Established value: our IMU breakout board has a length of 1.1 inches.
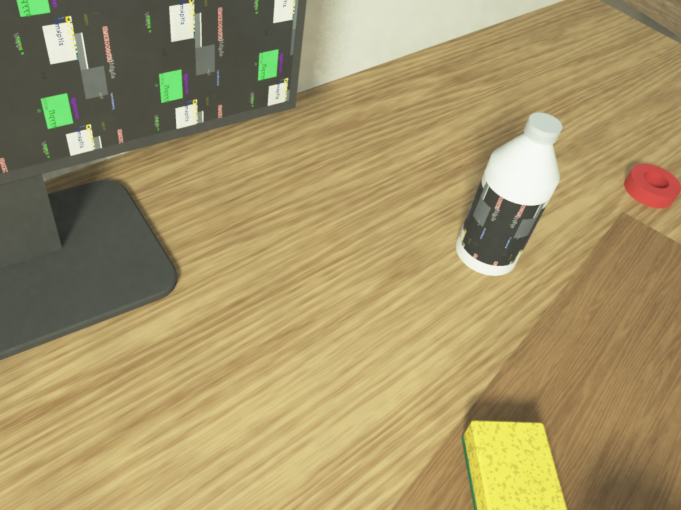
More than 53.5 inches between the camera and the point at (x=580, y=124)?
Nope
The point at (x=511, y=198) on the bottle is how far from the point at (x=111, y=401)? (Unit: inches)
15.3 inches
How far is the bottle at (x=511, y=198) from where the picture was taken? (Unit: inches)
22.9 inches
